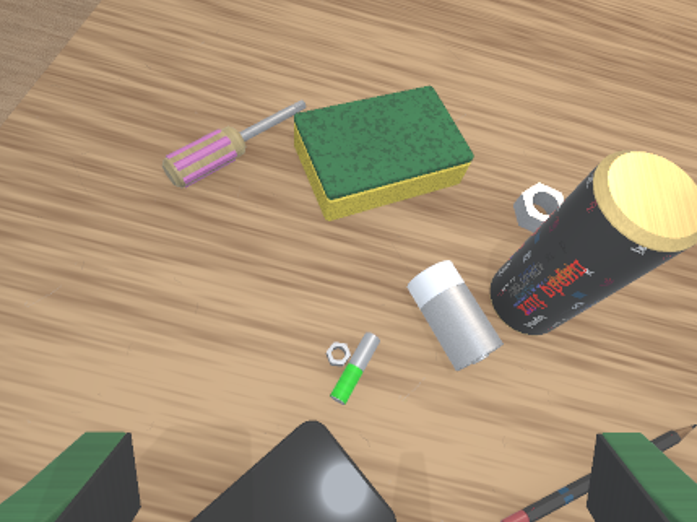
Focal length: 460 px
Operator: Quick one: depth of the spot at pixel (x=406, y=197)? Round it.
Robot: ~0.34m.
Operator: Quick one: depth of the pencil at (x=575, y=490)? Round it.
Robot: ~0.26m.
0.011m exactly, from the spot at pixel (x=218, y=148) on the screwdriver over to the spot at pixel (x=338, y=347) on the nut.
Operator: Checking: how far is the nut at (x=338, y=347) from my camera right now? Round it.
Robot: ~0.28m.
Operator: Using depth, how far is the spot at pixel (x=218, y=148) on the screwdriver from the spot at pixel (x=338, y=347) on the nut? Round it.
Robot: 0.011m can't be right. It looks like about 0.16m.
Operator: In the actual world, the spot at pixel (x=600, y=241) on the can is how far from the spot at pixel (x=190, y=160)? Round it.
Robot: ~0.25m.
